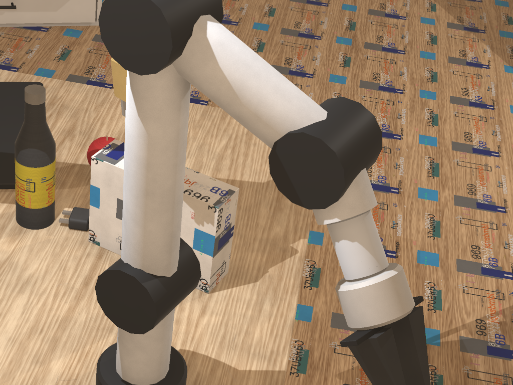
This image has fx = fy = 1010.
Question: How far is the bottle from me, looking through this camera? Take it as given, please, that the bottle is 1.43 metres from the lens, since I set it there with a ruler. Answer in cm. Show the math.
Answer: Depth ≈ 143.0 cm (your figure)
So the depth is 143.0 cm.
